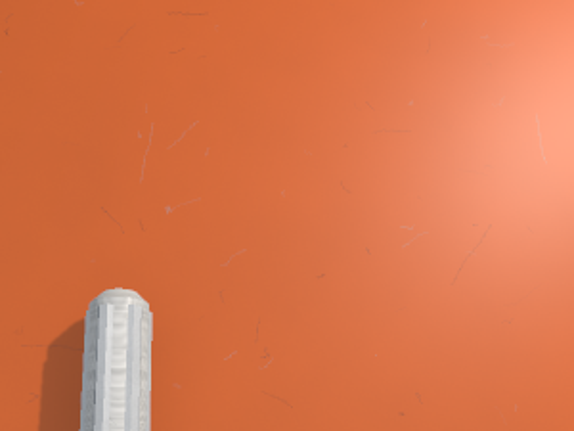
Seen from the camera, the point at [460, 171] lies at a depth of 22 cm.
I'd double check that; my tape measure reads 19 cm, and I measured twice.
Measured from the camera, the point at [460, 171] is 19 cm away.
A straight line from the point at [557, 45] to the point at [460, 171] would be 5.6 cm long.
